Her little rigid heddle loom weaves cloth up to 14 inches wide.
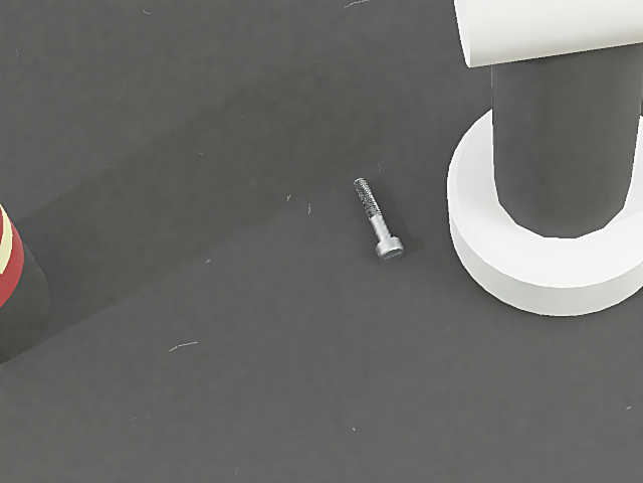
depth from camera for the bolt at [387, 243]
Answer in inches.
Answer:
The bolt at [387, 243] sits about 25 inches away.
